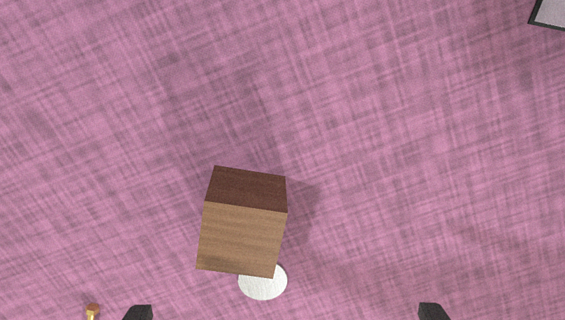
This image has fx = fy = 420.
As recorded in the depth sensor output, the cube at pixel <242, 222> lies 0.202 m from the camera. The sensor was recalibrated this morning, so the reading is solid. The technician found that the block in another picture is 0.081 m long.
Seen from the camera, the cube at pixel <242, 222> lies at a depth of 0.202 m.
